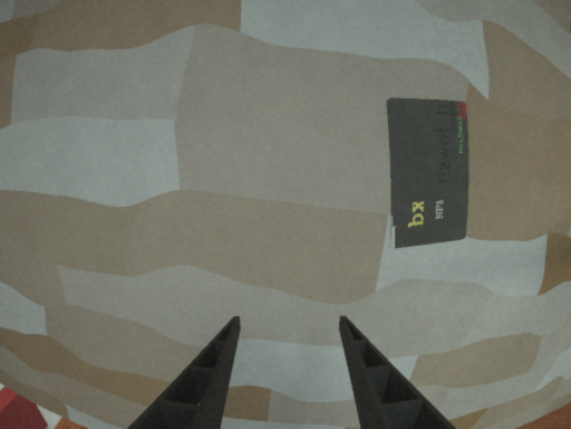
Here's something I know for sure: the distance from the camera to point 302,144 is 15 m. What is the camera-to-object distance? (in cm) About 15 cm, going by the photo. Is 15 m a typo?
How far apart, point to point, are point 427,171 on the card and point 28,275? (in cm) 29.6 cm.
